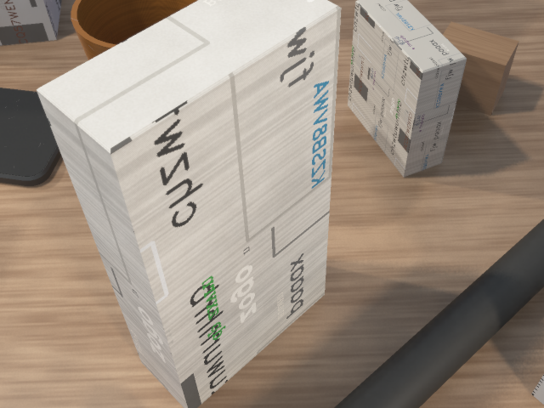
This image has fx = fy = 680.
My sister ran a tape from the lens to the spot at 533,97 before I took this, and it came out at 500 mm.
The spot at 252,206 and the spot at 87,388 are 158 mm apart.
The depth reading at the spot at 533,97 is 500 mm.
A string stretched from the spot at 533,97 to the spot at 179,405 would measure 337 mm.
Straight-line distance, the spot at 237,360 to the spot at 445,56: 209 mm.
